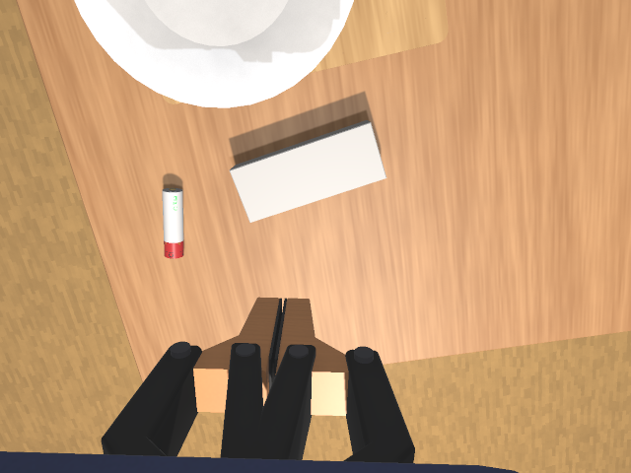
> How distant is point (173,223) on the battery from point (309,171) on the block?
137 millimetres
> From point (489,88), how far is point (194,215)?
294 millimetres
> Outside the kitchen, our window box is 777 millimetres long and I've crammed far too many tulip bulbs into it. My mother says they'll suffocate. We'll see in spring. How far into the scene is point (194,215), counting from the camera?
426 millimetres
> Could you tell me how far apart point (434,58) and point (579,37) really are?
124 millimetres
